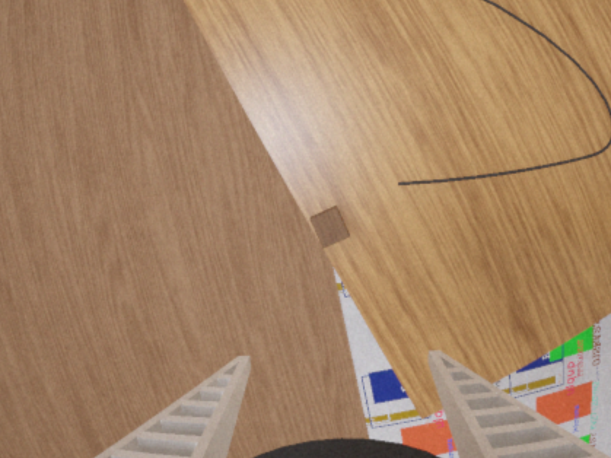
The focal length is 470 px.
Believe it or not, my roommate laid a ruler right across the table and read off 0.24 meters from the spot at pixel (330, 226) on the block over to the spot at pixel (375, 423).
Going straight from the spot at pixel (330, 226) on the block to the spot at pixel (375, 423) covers 0.24 meters.
